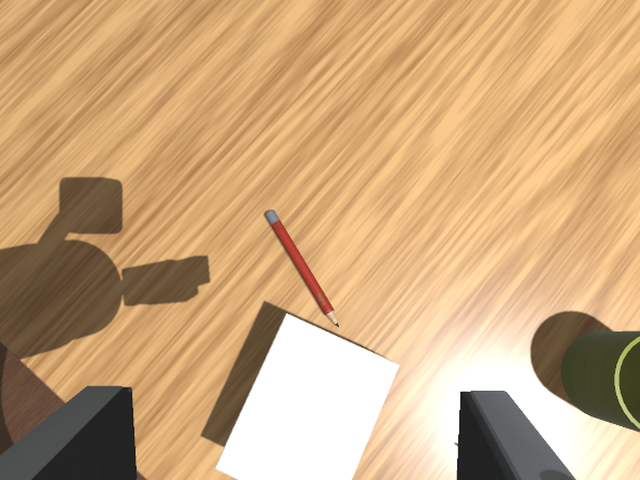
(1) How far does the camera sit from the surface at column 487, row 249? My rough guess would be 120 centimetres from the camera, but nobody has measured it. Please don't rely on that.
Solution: roughly 47.8 centimetres
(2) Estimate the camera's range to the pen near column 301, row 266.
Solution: roughly 47 centimetres
